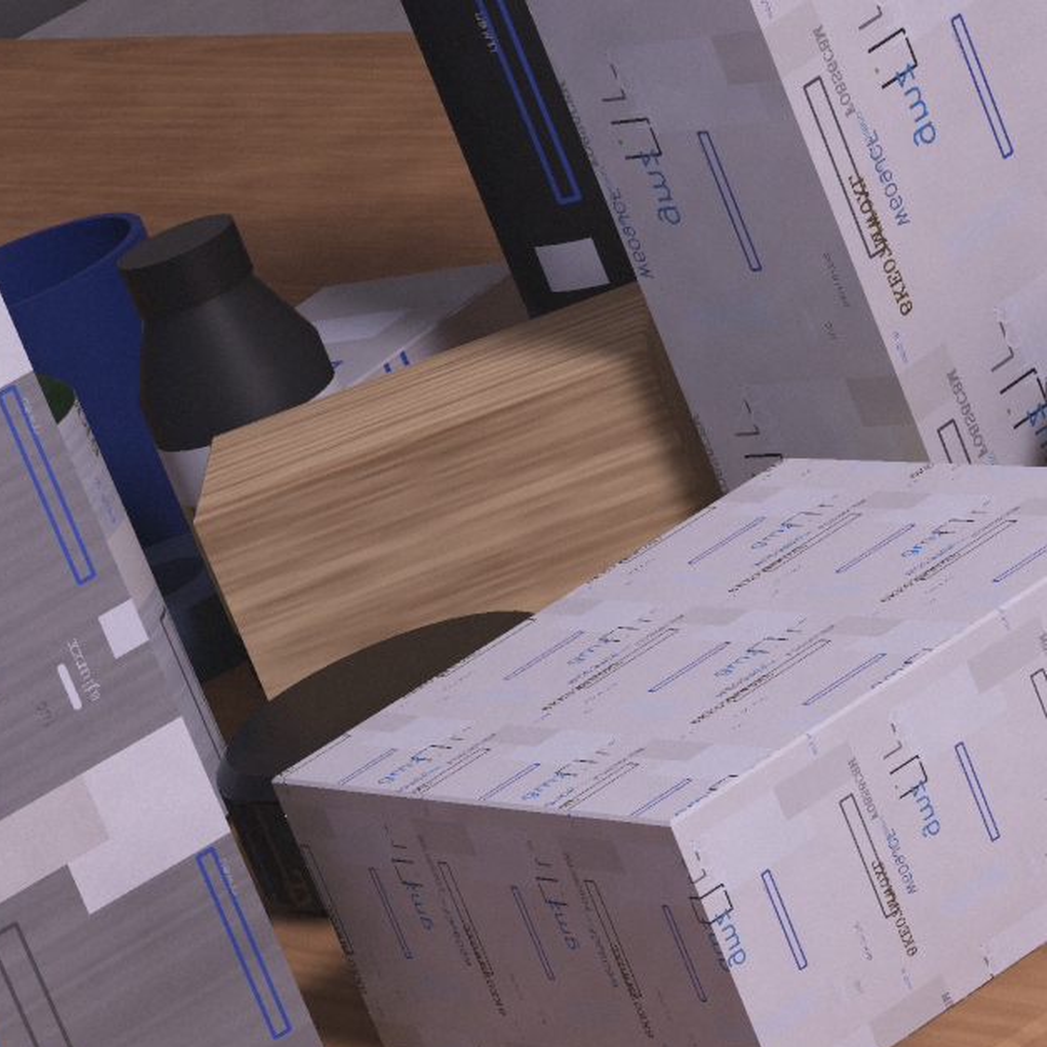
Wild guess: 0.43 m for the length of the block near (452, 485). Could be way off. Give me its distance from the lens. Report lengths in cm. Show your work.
Physical size ≈ 11.4 cm
Edges: (219, 582), (689, 408)
Size in the image = √((689 - 219)² + (582 - 408)²) = 501 px
Focal length ≈ 7160 px
Distance = focal length × physical size / size in the image = 7160 × 11.4 / 501 = 162.9 cm
